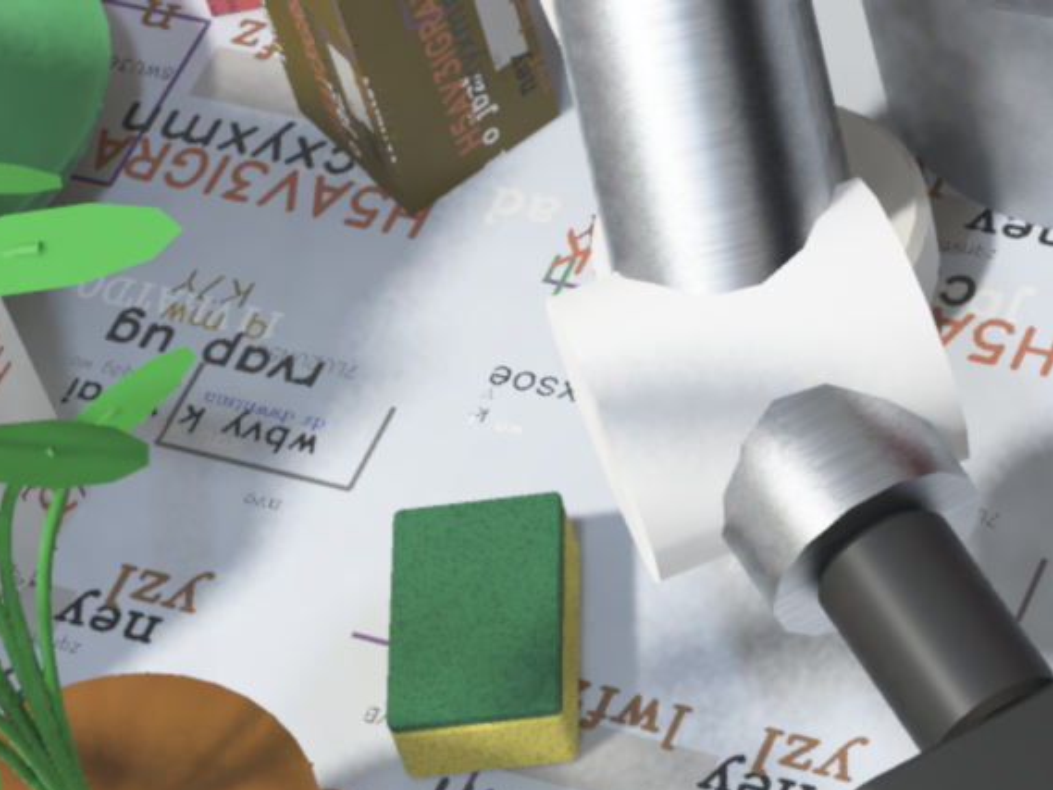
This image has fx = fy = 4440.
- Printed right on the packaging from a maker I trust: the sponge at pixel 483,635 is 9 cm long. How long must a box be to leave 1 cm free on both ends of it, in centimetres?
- 11 cm
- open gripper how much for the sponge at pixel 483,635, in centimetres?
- 6 cm
